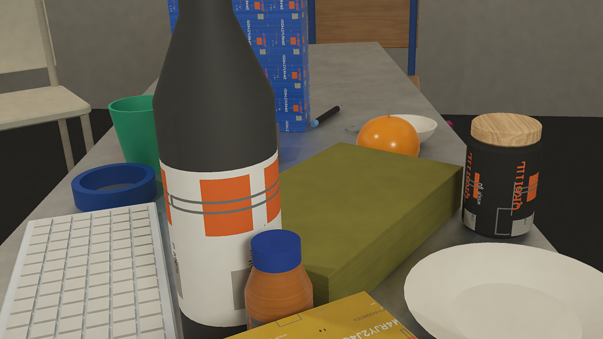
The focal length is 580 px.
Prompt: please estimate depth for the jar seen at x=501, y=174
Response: ~52.7 cm

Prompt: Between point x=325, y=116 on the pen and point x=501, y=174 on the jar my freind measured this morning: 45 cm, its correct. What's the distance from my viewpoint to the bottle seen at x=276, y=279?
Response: ~34.8 cm

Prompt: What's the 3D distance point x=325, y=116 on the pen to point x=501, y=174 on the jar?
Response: 45 cm

